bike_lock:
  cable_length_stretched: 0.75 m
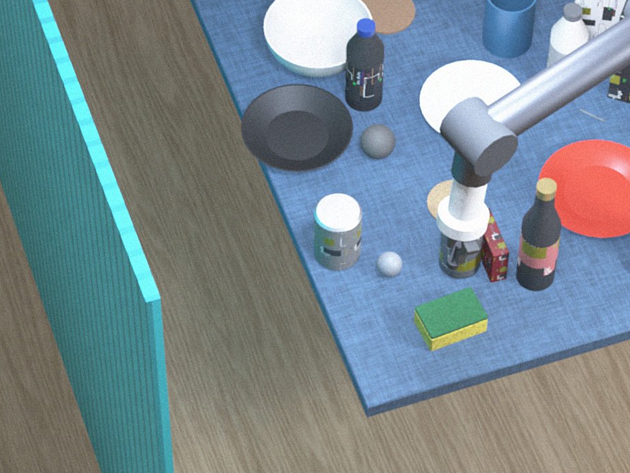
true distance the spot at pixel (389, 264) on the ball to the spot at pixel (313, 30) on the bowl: 0.52 m
